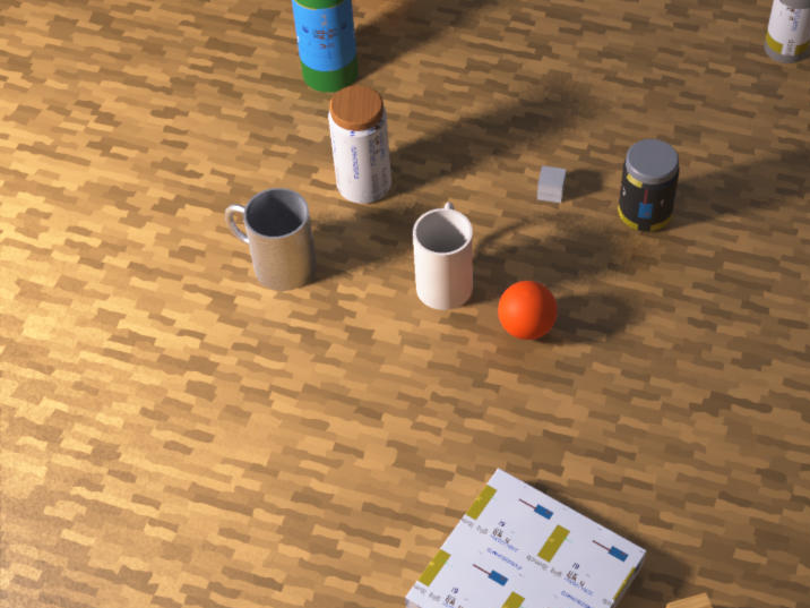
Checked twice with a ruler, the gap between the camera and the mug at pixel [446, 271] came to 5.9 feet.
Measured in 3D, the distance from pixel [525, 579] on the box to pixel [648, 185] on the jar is 1.8 feet.
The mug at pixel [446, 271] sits 5.9 feet from the camera.
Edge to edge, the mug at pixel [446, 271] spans 0.2 feet.
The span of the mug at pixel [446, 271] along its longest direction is 0.4 feet.
